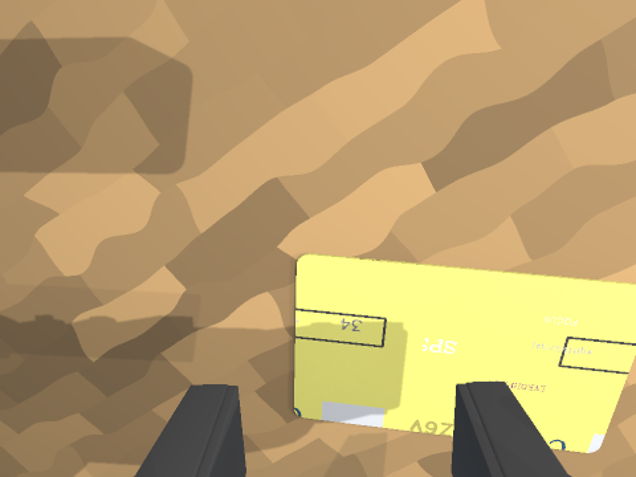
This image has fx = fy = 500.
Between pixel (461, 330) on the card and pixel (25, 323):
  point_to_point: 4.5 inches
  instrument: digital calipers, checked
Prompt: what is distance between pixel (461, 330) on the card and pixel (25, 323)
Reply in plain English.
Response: I get 4.5 inches.

